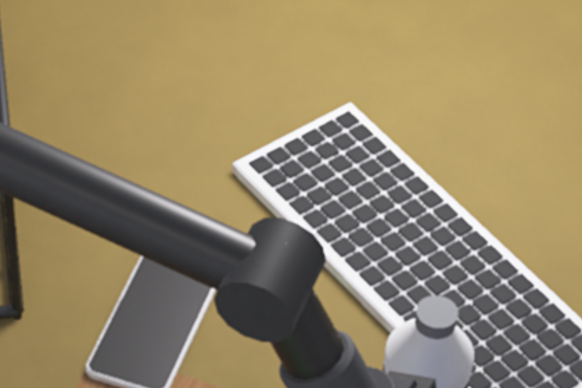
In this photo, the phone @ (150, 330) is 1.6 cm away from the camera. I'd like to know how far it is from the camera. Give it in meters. About 1.63 meters, going by the photo. Is 1.6 cm a typo?
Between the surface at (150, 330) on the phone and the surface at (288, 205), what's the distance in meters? 0.18 meters
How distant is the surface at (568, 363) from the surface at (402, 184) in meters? 0.23 meters
